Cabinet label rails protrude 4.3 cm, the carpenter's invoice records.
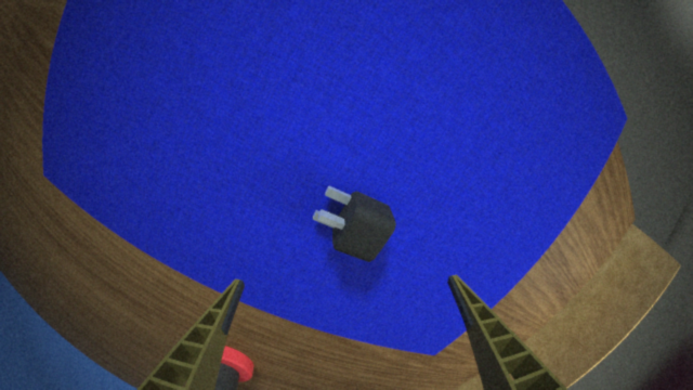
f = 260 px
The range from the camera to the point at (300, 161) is 18.2 cm.
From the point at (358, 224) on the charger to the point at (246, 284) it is 14.2 cm.
